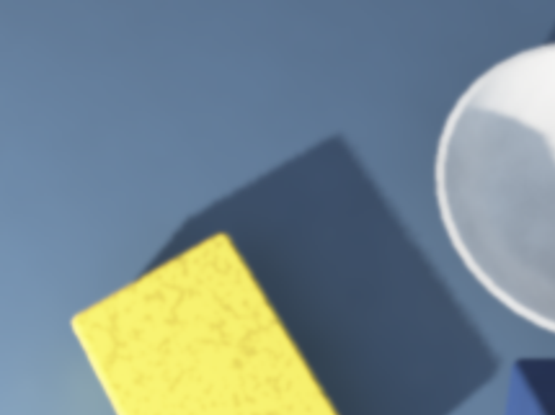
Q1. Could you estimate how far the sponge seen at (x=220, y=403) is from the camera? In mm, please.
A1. 377 millimetres

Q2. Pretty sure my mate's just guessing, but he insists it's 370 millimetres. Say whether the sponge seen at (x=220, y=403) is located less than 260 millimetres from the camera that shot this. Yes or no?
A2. No

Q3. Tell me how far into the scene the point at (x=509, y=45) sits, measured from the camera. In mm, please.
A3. 461 millimetres

